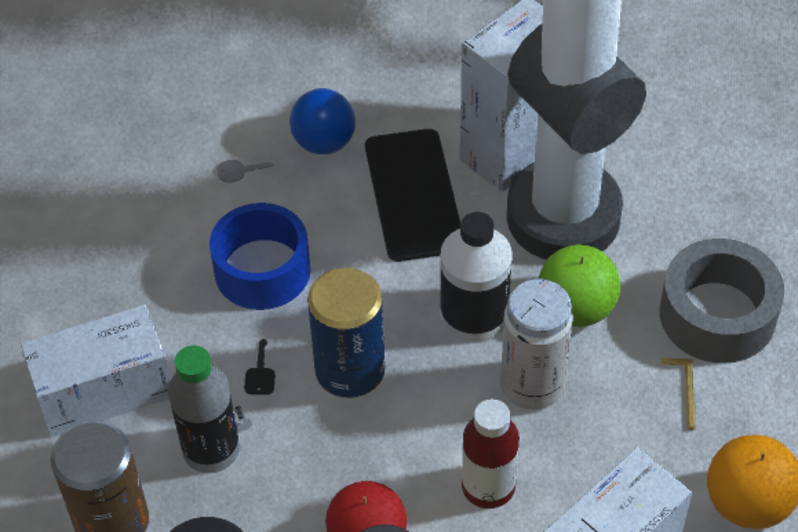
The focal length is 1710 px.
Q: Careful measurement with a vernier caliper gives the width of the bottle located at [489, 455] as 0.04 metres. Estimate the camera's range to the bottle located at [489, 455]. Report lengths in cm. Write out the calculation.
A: Physical size = 4.0 cm, as given
Edge pixels: (463, 452), (517, 455)
Size in pixels = √((517 − 463)² + (455 − 452)²) = 54 px
Depth = focal length × physical size / size in pixels = 1710 × 4.0 / 54 = 126.7 cm
